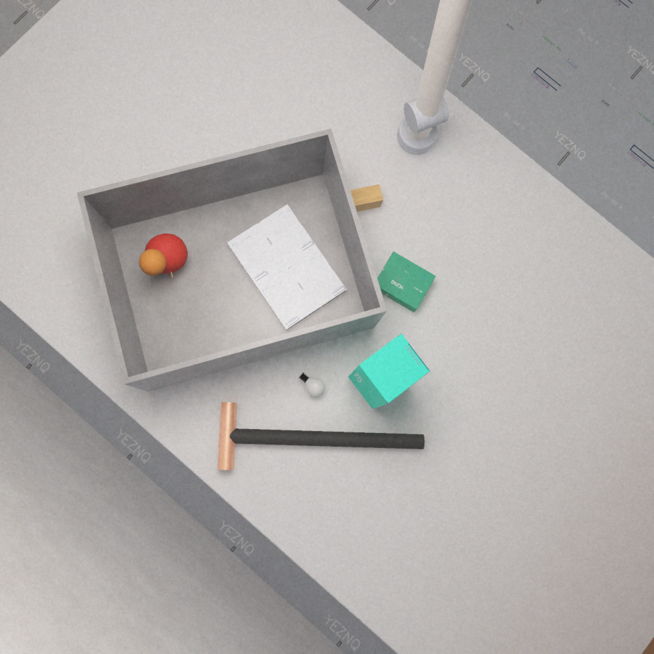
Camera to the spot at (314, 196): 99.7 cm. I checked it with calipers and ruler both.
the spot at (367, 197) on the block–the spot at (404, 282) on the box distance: 12.9 cm
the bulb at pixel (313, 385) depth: 93.2 cm
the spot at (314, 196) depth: 99.7 cm
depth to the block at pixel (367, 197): 97.1 cm
